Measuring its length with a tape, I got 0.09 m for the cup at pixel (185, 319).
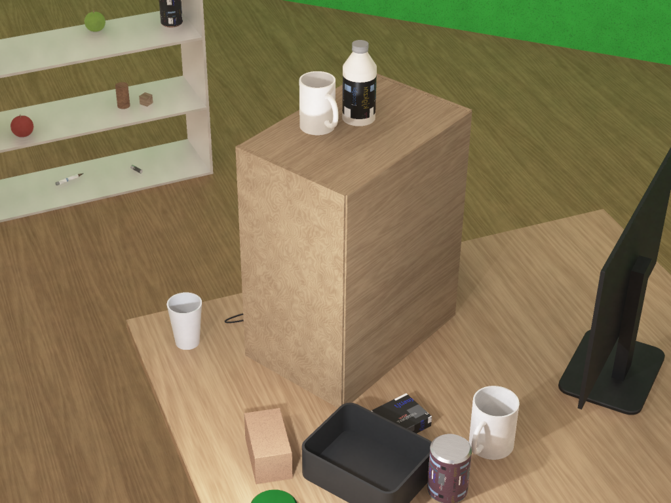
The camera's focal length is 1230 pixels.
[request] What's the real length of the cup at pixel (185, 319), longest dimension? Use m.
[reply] 0.09 m
